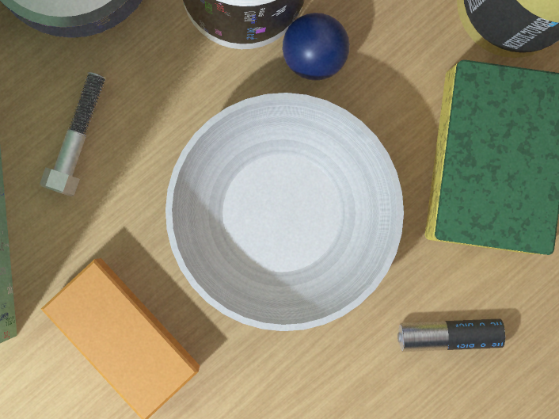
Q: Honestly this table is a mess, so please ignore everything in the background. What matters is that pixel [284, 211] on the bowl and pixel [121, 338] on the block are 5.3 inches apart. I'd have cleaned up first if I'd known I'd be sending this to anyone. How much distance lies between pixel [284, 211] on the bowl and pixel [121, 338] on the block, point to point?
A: 5.3 inches
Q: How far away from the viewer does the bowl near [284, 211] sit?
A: Approx. 27.1 inches
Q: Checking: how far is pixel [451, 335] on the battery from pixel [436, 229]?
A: Approx. 2.9 inches
